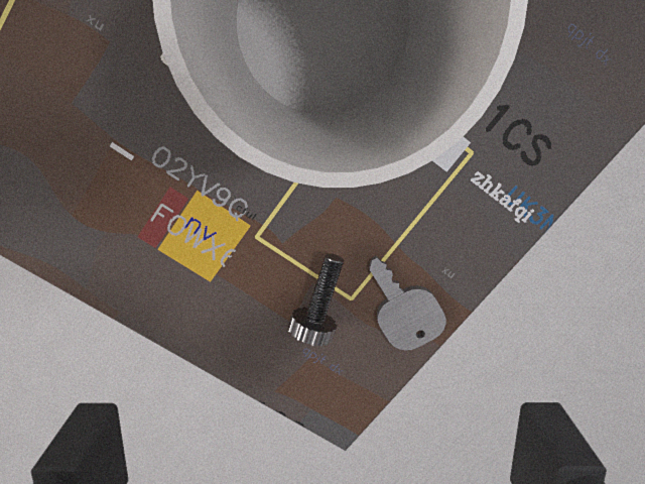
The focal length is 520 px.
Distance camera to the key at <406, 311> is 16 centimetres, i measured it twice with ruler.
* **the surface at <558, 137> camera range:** 15 centimetres
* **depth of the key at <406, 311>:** 16 centimetres
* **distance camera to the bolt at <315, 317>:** 15 centimetres
